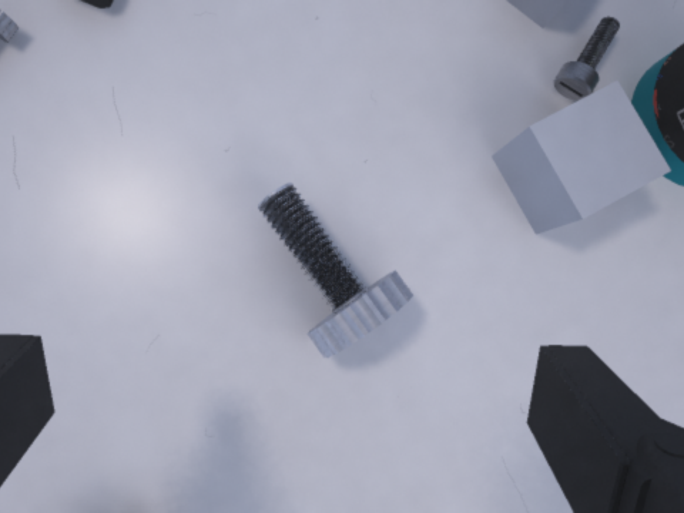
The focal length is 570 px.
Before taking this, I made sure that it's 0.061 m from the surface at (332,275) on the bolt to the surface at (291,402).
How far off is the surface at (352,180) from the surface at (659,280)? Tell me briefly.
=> Straight line: 0.145 m.
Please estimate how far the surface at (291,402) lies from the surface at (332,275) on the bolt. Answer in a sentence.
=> I get 0.061 m.
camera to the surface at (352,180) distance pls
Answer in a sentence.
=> It's 0.254 m away.
